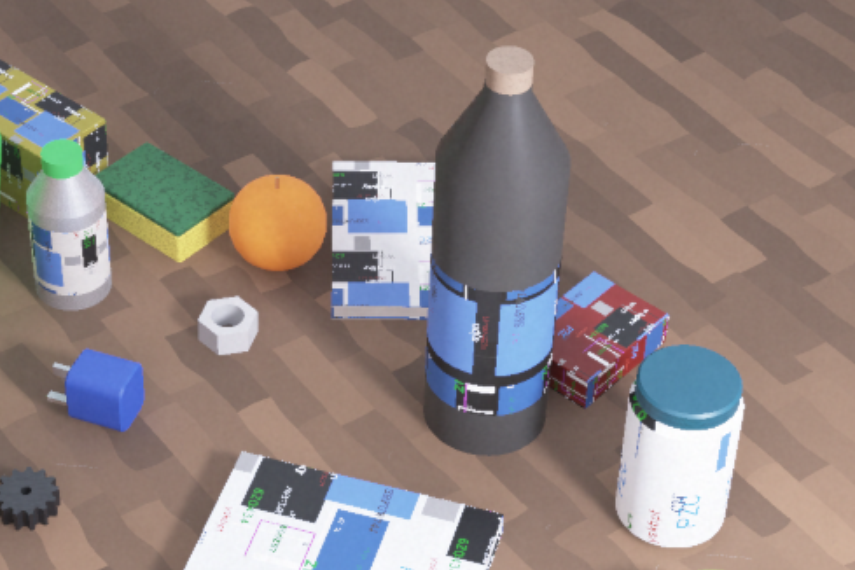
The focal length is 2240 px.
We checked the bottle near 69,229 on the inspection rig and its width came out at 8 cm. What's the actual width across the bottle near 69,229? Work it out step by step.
Physical size ≈ 8.0 cm (your figure)
Answer: 8.0 cm
